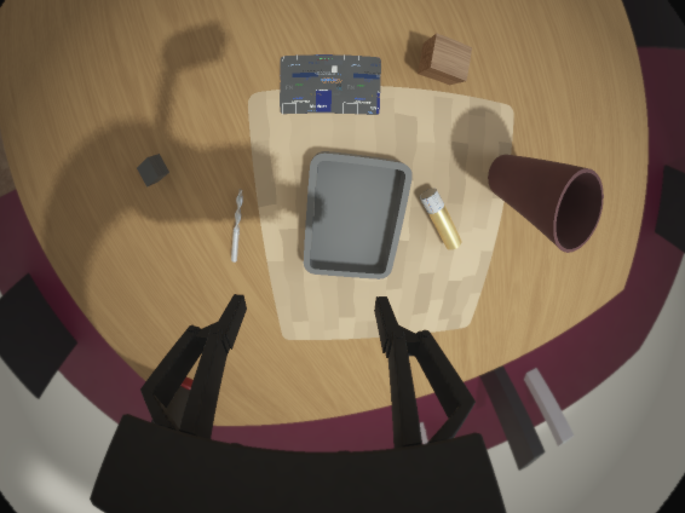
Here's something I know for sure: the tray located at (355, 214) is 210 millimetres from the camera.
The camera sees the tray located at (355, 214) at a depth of 210 millimetres.
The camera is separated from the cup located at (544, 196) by 125 millimetres.
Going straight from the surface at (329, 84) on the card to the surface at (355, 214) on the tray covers 107 millimetres.
